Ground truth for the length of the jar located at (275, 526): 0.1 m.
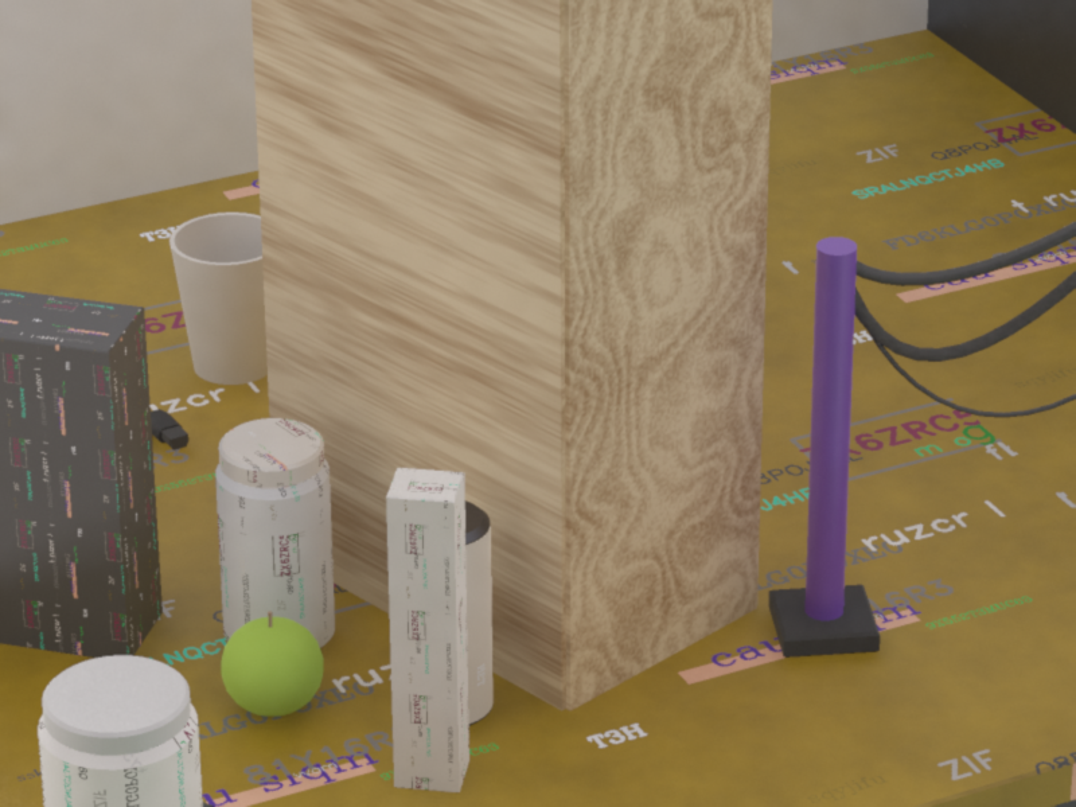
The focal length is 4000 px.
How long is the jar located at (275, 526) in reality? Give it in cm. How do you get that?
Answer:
Actual size ≈ 10.0 cm, as given
No estimate is needed, so the answer is 10.0 cm.
